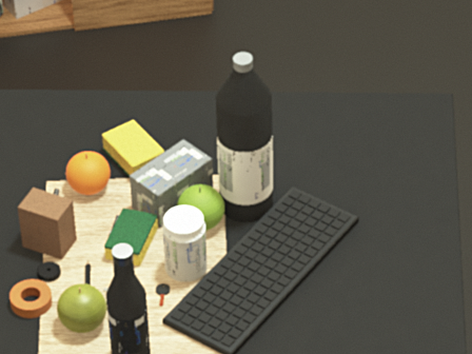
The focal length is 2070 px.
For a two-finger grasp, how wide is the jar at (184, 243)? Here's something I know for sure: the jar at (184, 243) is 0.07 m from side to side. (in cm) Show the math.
Actual span = 7.0 cm (given)
Answer: 7.0 cm
